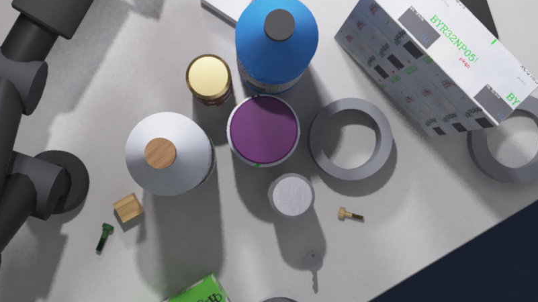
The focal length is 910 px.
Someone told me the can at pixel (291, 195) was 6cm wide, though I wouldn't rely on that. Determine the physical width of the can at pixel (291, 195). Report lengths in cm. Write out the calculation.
Depth ≈ 104.8 cm
Opposite edges: (266, 195), (314, 195)
Size in pixels = 314 - 266 = 48 px
True size = depth * size in pixels / focal length = 104.8 * 48 / 910 = 5.5 cm
